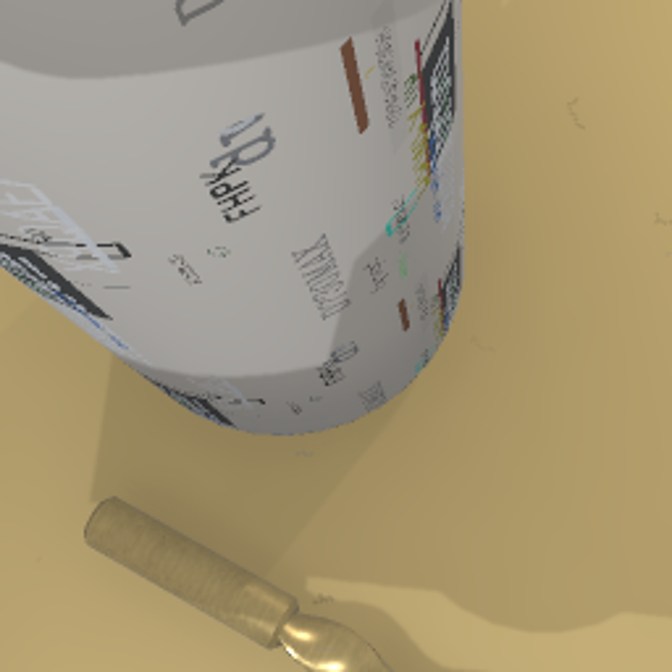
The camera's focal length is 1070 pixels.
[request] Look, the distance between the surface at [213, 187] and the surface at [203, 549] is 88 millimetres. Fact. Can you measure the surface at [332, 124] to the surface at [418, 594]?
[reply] 93 millimetres
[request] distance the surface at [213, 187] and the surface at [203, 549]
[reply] 88 millimetres
